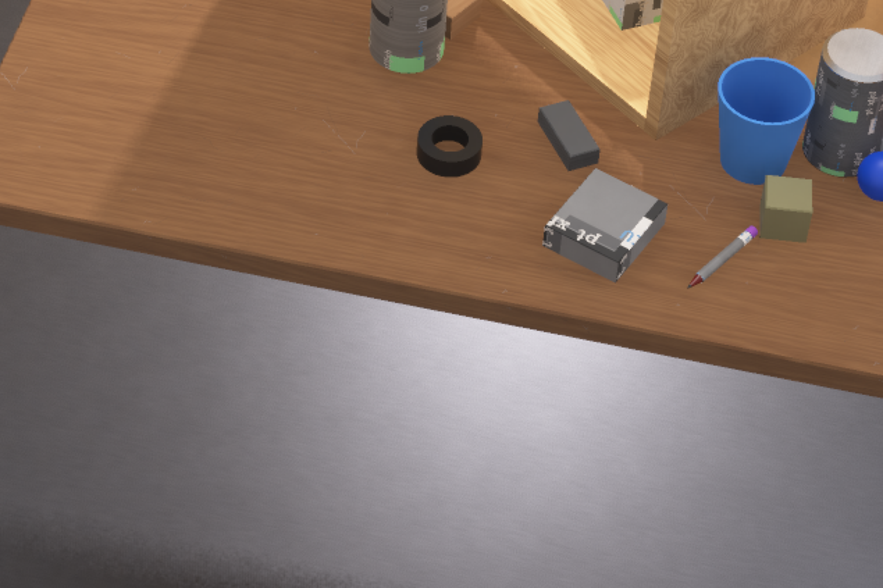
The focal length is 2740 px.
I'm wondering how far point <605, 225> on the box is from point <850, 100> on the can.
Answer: 0.23 m
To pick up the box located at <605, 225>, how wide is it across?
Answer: 0.08 m
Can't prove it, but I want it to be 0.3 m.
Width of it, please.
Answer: 0.08 m
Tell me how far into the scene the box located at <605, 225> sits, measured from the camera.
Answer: 2.27 m
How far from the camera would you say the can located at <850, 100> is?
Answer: 2.29 m
